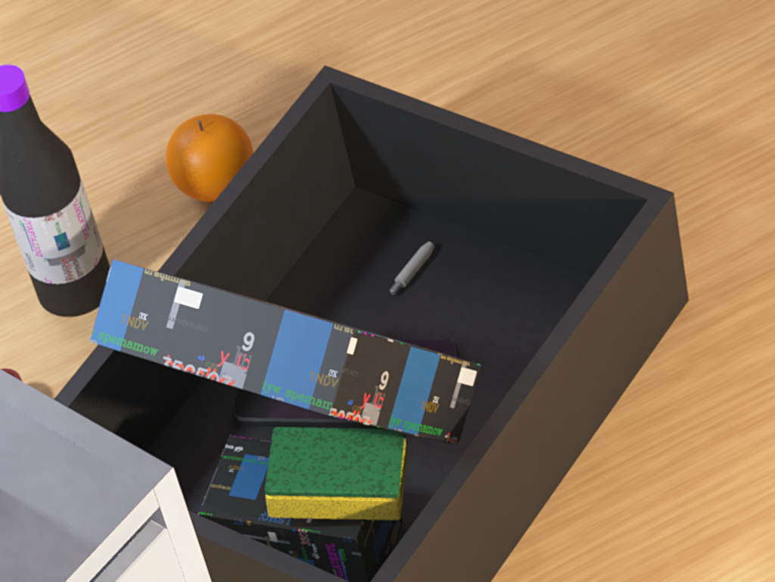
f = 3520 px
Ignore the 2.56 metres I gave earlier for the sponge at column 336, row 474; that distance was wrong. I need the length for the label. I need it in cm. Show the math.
Depth ≈ 238.3 cm
Endpoints: (267, 471), (404, 474)
Span in the image = sqrt((404 - 267)^2 + (474 - 471)^2) = 137 px
True span = depth * span in the image / focal length = 238.3 * 137 / 3520 = 9.3 cm
